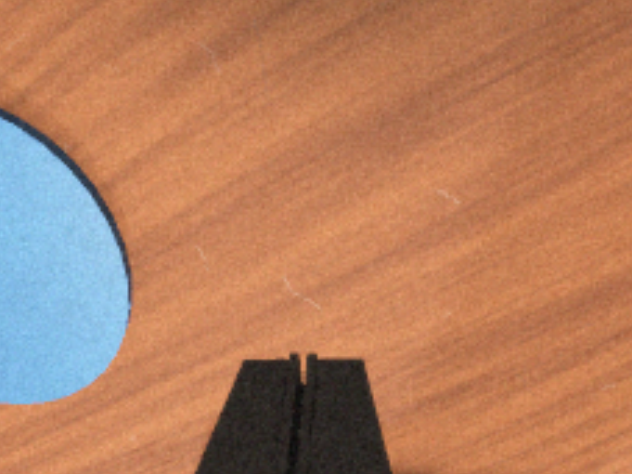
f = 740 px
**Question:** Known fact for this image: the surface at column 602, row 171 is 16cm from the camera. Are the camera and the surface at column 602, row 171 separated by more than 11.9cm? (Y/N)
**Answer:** Y

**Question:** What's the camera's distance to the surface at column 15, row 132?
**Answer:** 15.8cm

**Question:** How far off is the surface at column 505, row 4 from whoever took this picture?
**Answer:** 14.2cm

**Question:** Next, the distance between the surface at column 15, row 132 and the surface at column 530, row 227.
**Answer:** 12.2cm

